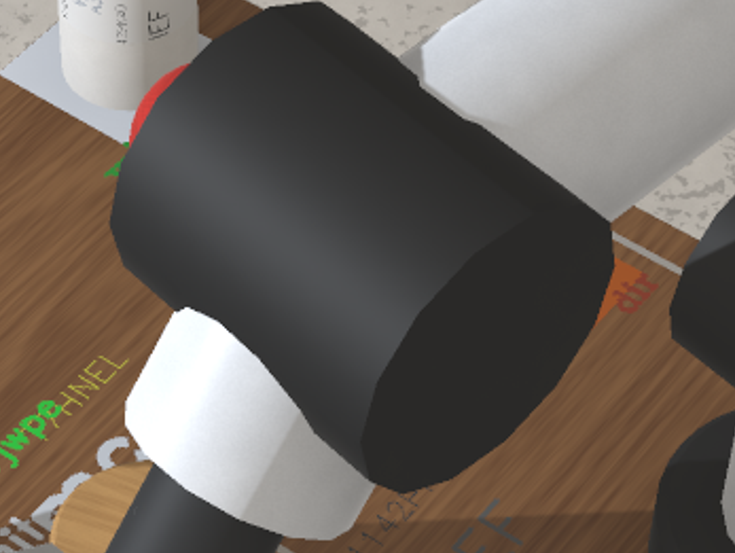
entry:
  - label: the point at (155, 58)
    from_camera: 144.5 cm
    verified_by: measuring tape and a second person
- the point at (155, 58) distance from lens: 144.5 cm
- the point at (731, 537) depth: 125.8 cm
